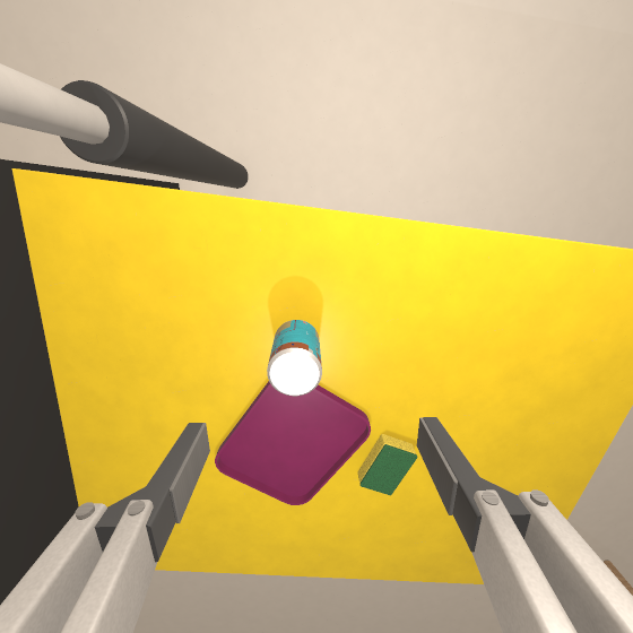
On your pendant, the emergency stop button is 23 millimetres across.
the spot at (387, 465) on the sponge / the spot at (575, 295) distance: 430 millimetres
